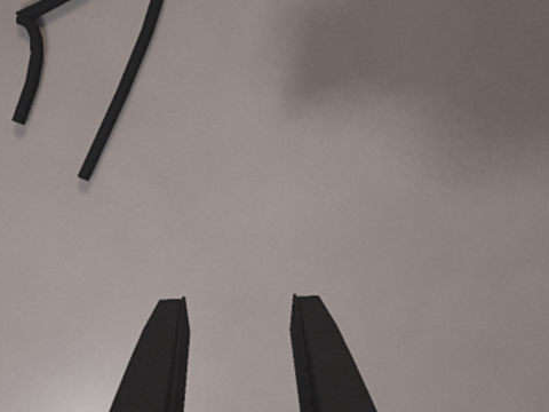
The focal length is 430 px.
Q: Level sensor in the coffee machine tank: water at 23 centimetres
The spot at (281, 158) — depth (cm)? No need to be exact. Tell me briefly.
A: I'd estimate 19 centimetres.
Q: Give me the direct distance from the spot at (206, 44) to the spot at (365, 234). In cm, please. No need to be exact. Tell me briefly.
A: Straight line: 11 centimetres.
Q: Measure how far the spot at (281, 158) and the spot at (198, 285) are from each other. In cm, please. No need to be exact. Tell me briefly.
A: 7 centimetres
